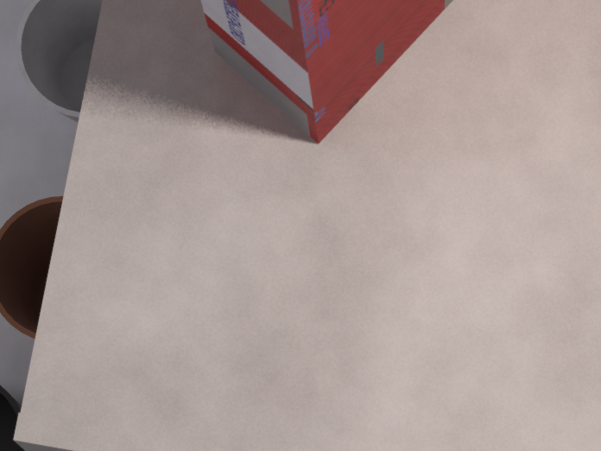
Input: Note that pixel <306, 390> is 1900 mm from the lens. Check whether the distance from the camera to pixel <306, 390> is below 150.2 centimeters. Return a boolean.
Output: false
